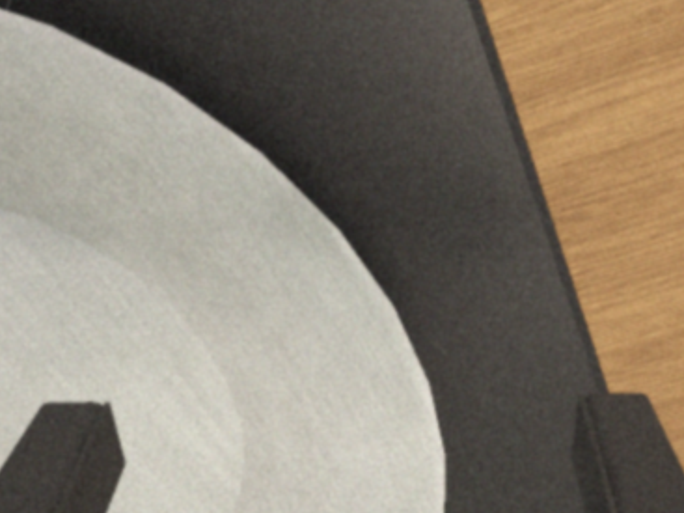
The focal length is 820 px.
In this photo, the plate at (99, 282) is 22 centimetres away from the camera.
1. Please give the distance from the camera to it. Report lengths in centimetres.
22
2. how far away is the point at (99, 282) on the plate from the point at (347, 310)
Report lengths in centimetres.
6.8
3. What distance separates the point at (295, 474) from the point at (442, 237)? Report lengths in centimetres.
8.3
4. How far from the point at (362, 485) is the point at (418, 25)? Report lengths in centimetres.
12.5
